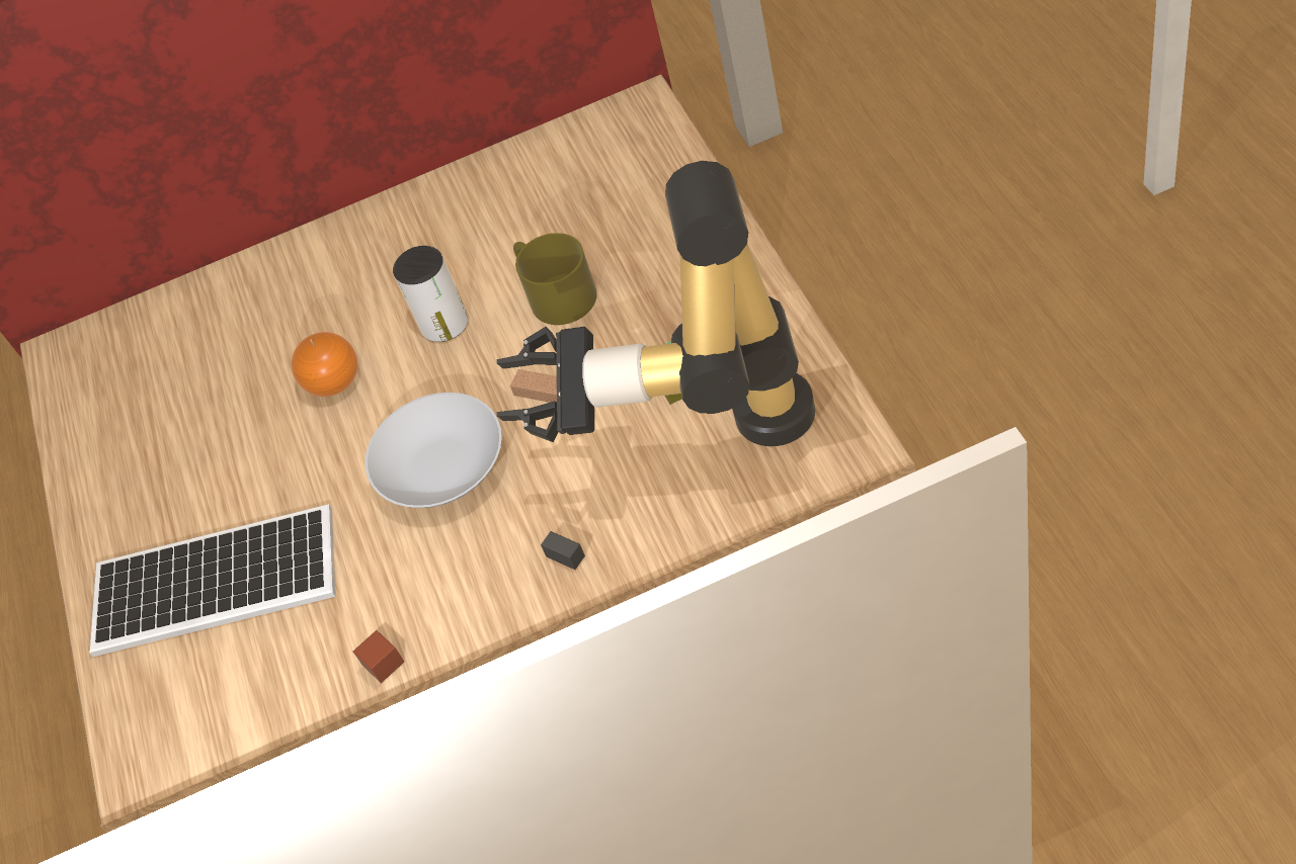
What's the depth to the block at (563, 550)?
180 centimeters
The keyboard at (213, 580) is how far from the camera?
189 centimeters
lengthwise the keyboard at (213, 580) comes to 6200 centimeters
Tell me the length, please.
About 30 centimeters, going by the photo. Is 6200 centimeters a typo?
